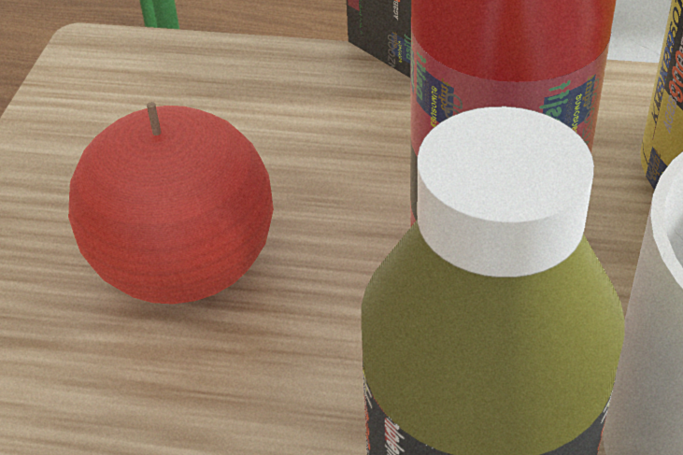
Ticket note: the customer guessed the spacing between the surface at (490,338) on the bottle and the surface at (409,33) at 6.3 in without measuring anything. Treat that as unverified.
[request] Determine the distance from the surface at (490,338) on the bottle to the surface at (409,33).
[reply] 9.2 in
